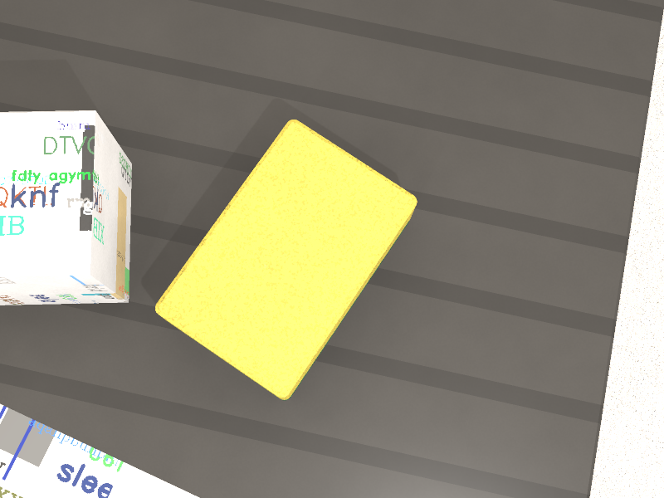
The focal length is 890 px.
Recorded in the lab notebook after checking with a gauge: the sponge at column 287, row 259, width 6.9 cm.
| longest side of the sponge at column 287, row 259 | 10.4 cm. |
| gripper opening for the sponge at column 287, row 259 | 6.9 cm. |
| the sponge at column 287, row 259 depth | 38.2 cm. |
